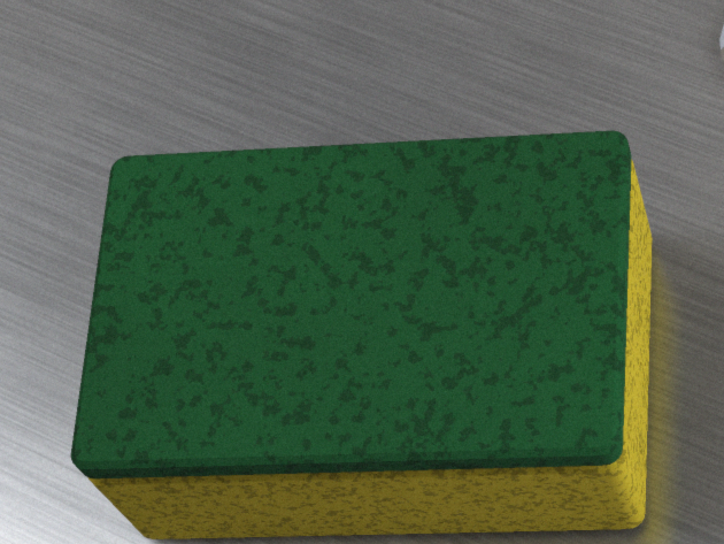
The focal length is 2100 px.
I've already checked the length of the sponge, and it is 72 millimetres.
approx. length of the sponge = 72 millimetres
